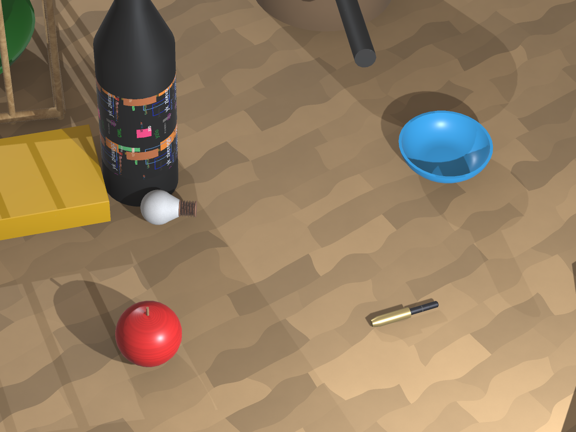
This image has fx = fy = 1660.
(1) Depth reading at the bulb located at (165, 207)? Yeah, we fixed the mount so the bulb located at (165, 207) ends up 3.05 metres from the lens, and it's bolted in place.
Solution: 3.05 metres
